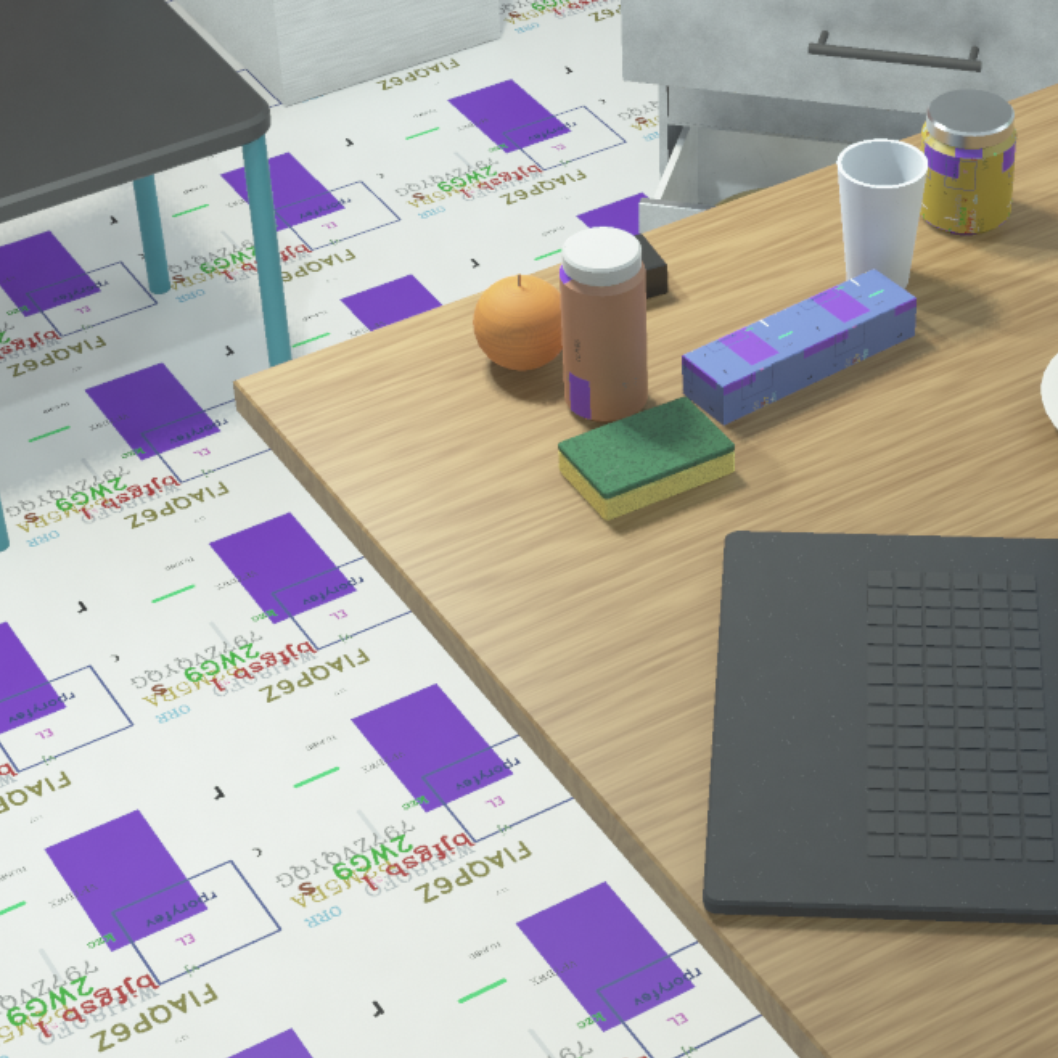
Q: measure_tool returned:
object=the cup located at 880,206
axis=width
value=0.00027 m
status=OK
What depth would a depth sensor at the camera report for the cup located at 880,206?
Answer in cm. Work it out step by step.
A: 0.00027 m can't be right, so I'll go by the picture.
Real span ≈ 5.9 cm
Endpoints: (841, 204), (919, 217)
Apparent span = √((919 - 841)² + (217 - 204)²) = 79 px
Focal length ≈ 2870 px
Distance = focal length · real span / apparent span = 2870 · 5.9 / 79 = 214.3 cm
